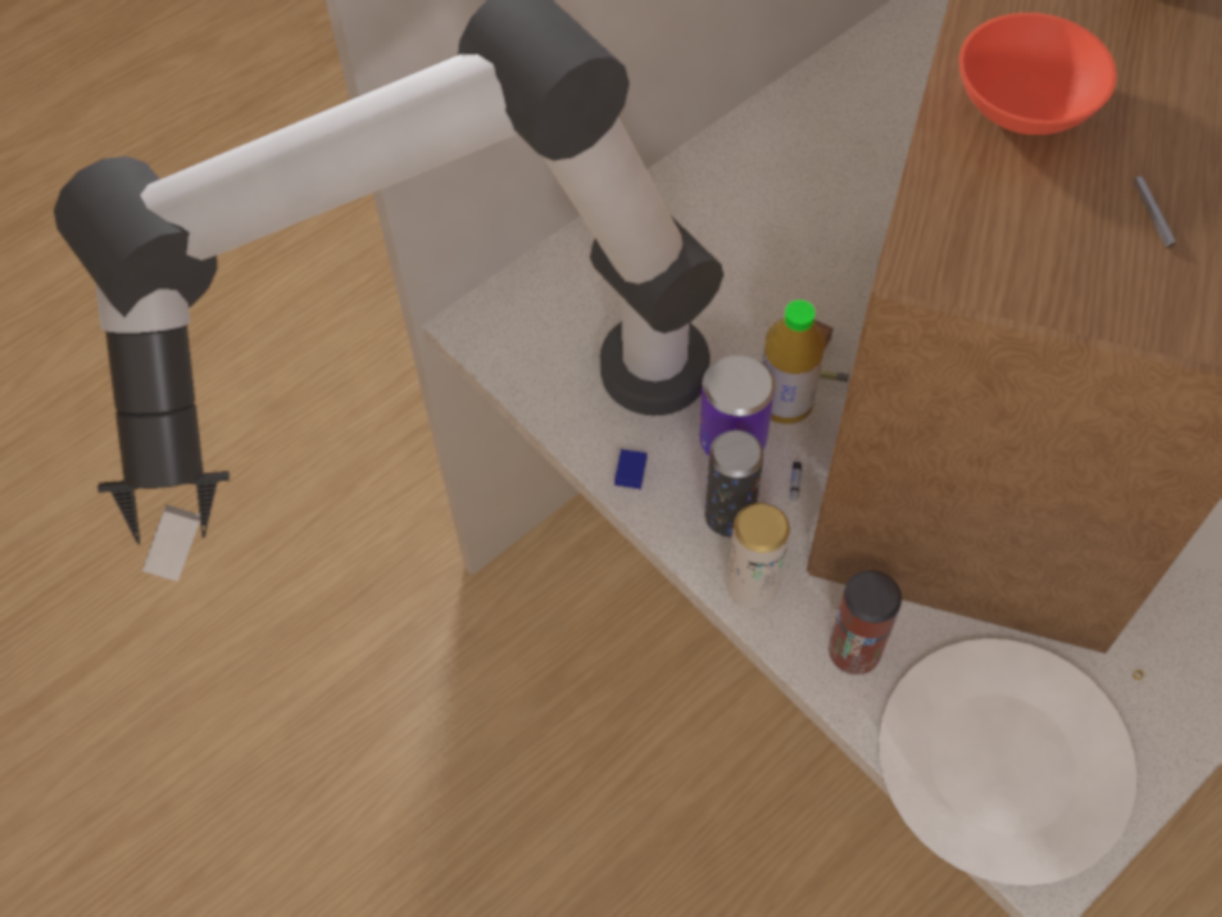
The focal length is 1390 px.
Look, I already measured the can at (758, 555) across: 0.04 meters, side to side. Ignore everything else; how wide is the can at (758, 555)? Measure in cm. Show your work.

Real size = 4.0 cm, as given
Answer: 4.0 cm
